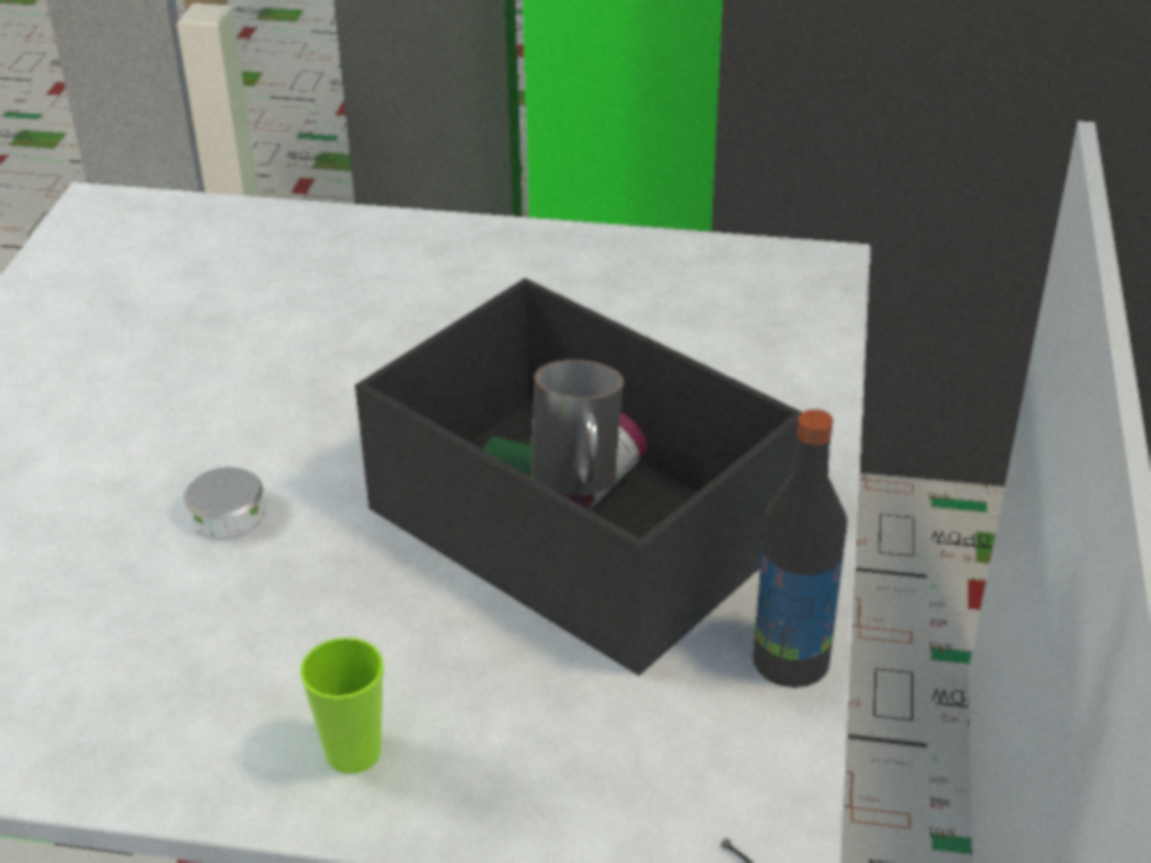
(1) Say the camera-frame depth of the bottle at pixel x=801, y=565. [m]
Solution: 1.53 m
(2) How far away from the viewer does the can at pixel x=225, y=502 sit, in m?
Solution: 1.79 m
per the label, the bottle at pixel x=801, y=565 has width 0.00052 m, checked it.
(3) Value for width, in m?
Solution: About 0.07 m, going by the photo. Is 0.00052 m a typo?
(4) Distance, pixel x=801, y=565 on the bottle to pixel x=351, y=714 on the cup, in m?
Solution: 0.42 m
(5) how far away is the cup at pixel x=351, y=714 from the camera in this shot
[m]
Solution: 1.49 m
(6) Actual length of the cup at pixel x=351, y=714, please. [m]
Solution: 0.13 m
